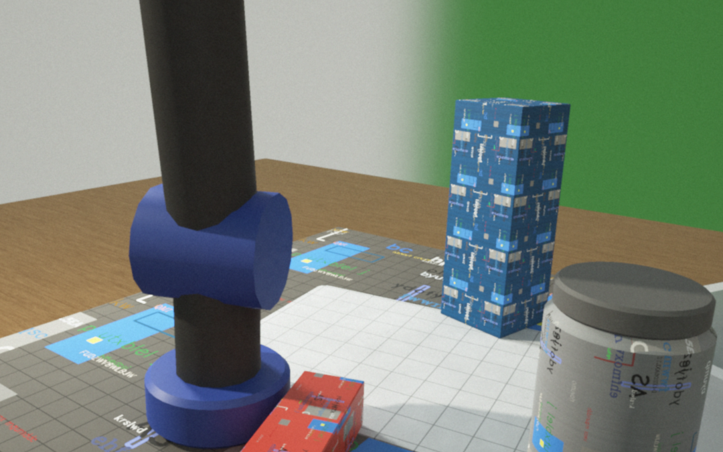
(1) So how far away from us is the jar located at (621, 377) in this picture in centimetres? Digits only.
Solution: 32.4
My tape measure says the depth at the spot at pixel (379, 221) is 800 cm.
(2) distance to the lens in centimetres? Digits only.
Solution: 800
